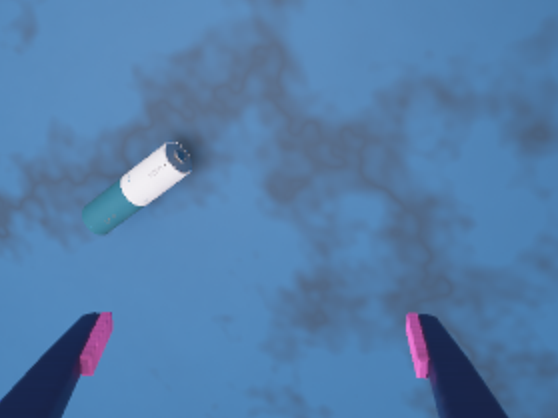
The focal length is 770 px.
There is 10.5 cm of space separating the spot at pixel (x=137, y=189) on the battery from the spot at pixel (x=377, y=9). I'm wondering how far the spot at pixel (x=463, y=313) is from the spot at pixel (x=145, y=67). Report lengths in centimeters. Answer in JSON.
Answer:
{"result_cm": 13.9}
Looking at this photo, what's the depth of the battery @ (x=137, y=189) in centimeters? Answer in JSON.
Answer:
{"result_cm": 27.3}
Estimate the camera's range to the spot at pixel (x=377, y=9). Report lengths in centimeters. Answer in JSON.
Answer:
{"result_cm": 23.2}
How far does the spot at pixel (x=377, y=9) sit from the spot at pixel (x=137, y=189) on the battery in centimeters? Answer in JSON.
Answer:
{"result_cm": 10.5}
